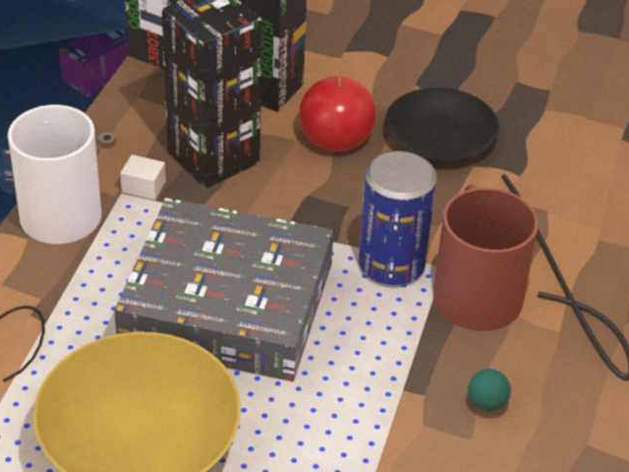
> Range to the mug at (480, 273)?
1.35 meters
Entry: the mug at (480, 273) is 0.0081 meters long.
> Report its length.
It looks closer to 0.13 meters, so I'd double-check that 0.0081 meters.
